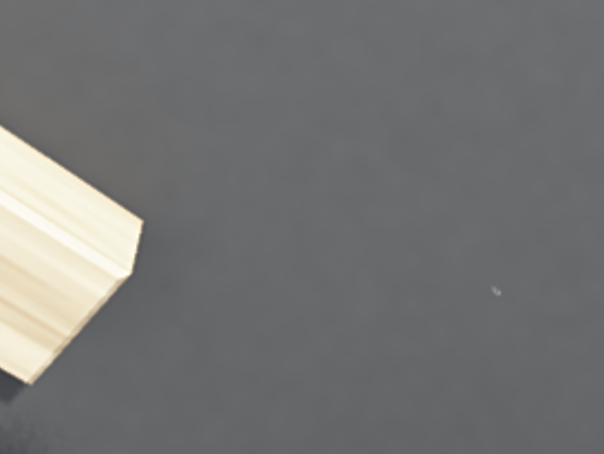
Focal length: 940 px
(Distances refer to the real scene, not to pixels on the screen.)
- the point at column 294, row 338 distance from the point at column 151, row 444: 3 centimetres.
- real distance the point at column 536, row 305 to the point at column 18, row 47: 9 centimetres.
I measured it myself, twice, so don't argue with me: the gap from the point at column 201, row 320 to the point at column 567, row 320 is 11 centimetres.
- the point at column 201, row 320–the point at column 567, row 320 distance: 11 centimetres.
